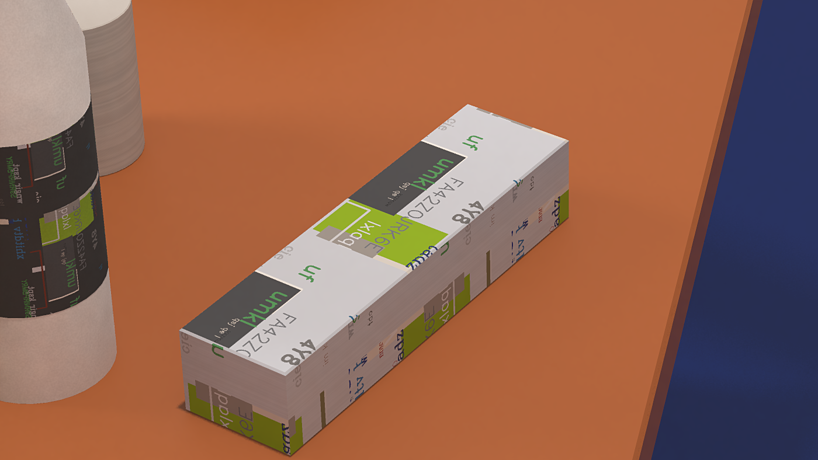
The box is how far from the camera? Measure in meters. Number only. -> 1.134
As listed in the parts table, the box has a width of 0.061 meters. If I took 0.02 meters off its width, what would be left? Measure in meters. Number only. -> 0.041
